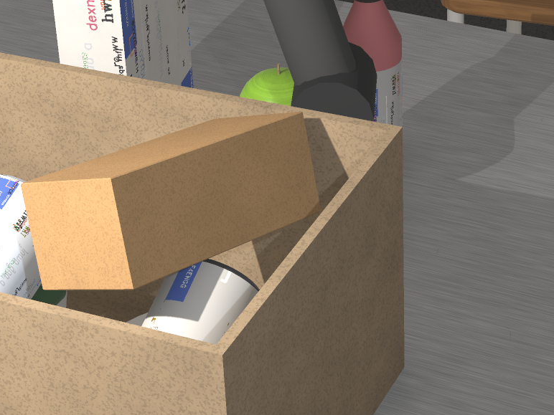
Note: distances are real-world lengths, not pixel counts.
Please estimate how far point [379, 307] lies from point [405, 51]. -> 0.59 m
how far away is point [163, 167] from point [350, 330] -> 0.2 m
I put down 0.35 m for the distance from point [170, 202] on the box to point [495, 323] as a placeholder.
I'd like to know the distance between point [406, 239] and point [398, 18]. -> 0.43 m
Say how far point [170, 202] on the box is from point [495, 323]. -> 0.38 m
